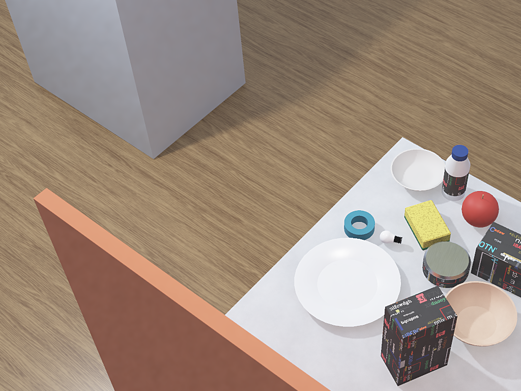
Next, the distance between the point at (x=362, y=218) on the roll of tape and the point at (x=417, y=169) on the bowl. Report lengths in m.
The direct distance between the point at (x=362, y=218) on the roll of tape and the point at (x=417, y=169) on the bowl works out to 0.17 m.
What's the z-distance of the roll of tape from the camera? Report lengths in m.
The z-distance from the camera to the roll of tape is 1.68 m.
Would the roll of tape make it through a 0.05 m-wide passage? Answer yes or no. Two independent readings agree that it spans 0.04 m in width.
Yes.
